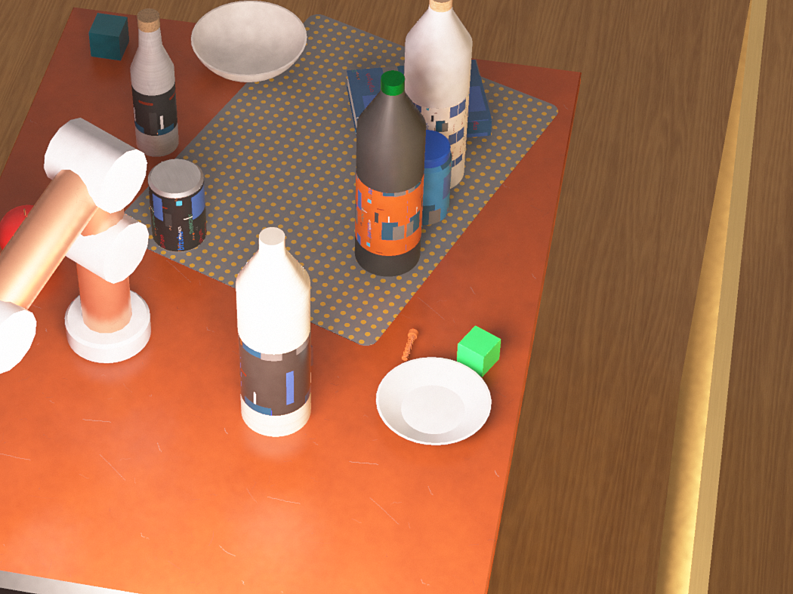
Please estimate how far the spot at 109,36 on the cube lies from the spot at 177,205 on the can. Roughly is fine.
0.4 meters
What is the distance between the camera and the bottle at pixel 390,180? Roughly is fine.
2.8 meters
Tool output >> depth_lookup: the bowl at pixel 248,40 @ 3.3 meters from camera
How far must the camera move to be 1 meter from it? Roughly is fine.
2.3 meters
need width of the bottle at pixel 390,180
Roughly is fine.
0.1 meters
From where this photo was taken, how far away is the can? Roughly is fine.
2.9 meters
